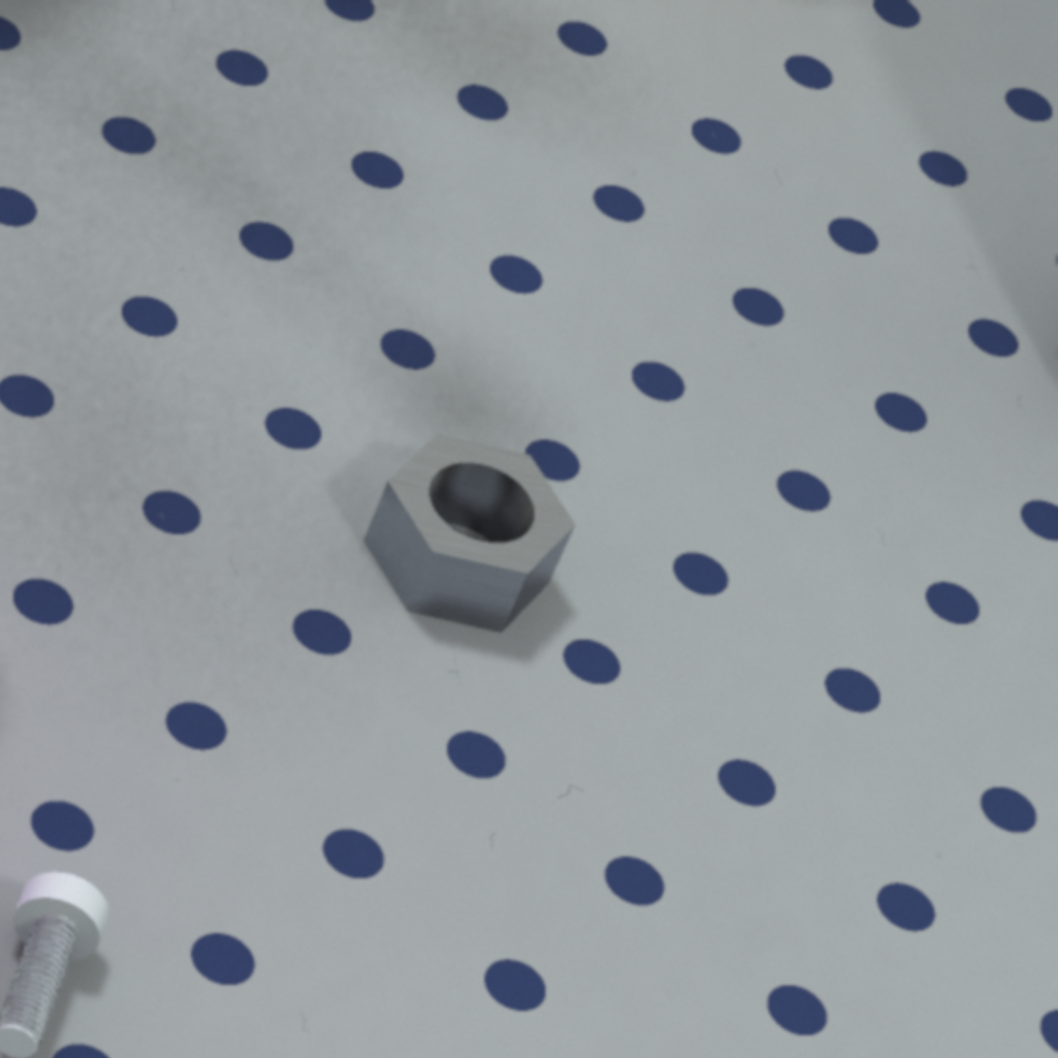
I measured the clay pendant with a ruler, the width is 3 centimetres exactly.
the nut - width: 3 centimetres.
